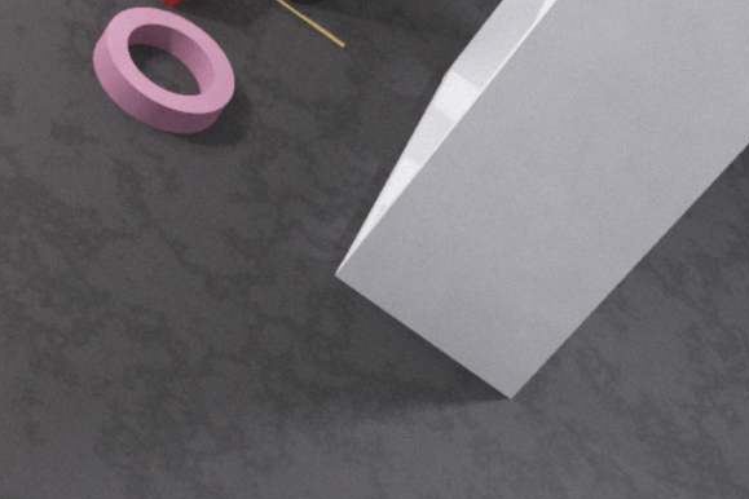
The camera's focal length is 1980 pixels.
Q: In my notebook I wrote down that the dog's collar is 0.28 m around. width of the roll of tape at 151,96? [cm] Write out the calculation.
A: Depth ≈ 153.8 cm
Edges: (105, 32), (222, 109)
Span in pixels = sqrt((222 - 105)^2 + (109 - 32)^2) = 140 px
True span = depth * span in pixels / focal length = 153.8 * 140 / 1980 = 10.9 cm
